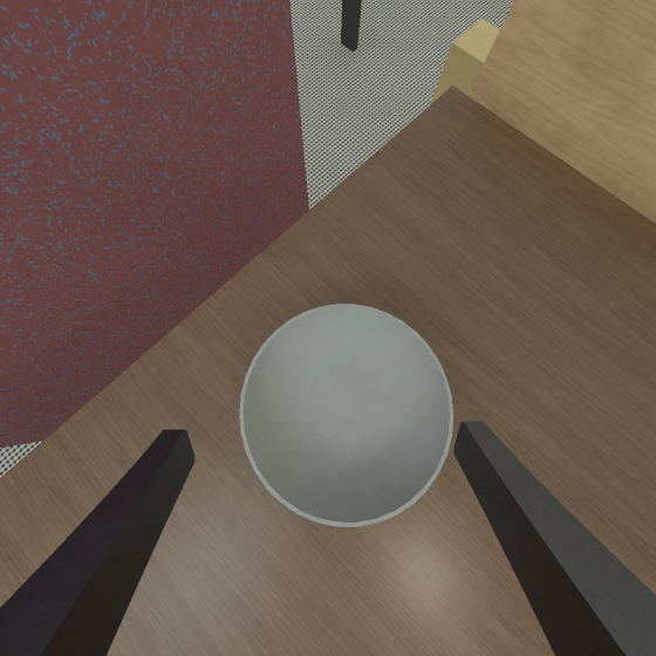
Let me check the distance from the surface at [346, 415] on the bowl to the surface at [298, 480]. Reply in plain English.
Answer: Taking depth into account, the surface at [346, 415] on the bowl and the surface at [298, 480] are 0.069m apart.
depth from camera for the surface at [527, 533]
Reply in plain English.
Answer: The surface at [527, 533] has a depth from the camera of 0.066m.
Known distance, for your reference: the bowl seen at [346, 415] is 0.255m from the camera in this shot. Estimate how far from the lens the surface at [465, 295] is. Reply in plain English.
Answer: The surface at [465, 295] has a depth from the camera of 0.288m.
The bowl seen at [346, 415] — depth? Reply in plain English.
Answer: Seen from the camera, the bowl seen at [346, 415] lies at a depth of 0.255m.
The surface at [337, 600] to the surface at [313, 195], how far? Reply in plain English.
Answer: Between the surface at [337, 600] and the surface at [313, 195], the distance is 1.492m.
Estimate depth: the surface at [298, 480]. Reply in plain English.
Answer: Along the camera's viewing axis, the surface at [298, 480] is 0.223m out.
